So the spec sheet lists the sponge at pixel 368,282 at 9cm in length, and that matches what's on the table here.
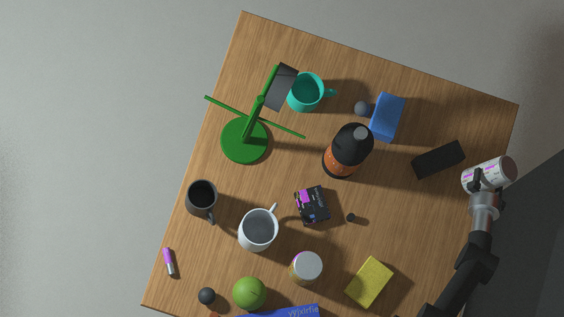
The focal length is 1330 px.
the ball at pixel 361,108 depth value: 259cm
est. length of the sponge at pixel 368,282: 9cm
